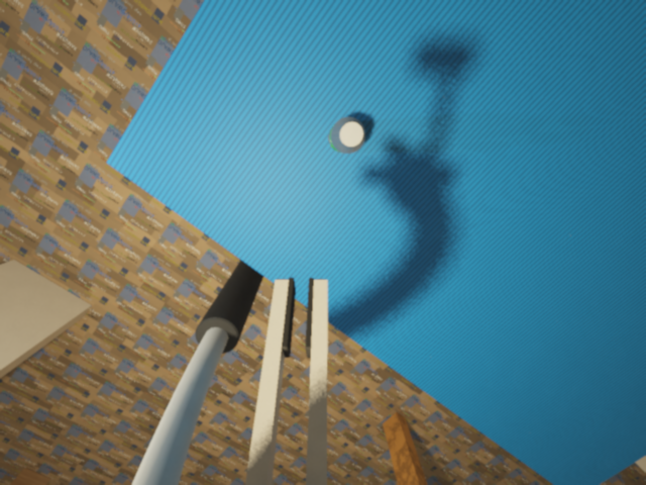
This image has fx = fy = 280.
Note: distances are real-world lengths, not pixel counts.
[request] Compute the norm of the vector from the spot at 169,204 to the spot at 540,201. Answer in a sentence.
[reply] That's roughly 69.6 centimetres.
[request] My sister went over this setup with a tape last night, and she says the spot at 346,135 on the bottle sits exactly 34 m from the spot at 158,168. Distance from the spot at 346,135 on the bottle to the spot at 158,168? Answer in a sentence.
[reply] Roughly 34.5 centimetres. The 34 m figure must have the wrong number or unit.
